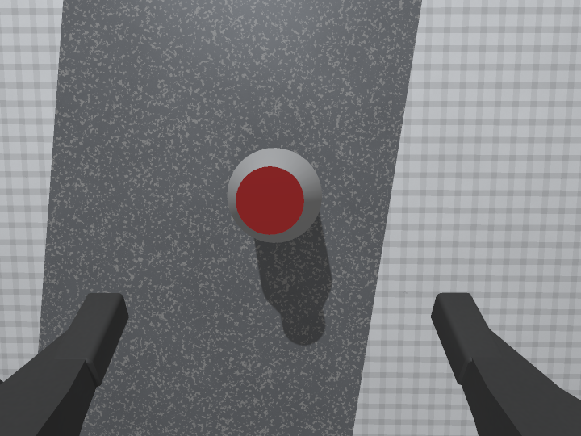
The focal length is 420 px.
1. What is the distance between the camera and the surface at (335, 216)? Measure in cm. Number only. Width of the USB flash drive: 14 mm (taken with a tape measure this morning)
31.4
